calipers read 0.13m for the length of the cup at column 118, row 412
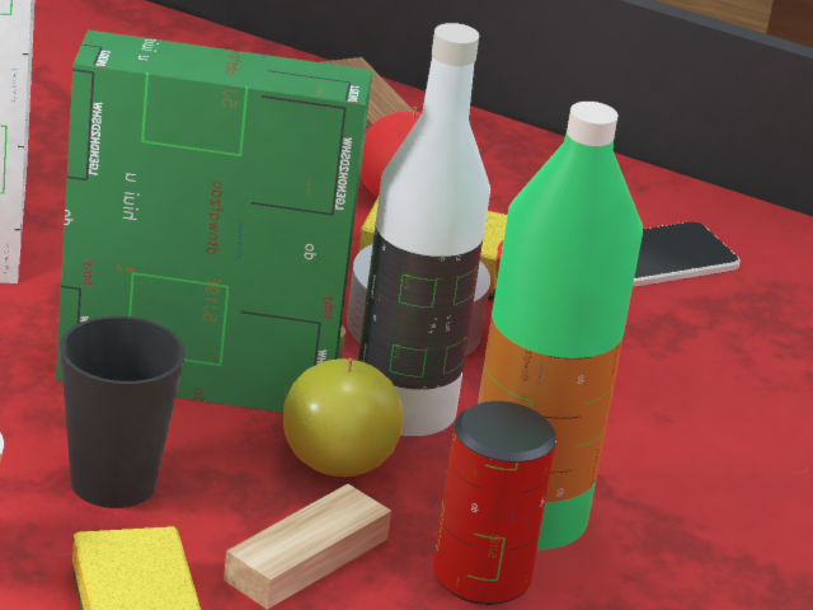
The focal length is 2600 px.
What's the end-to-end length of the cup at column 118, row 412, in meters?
0.13m
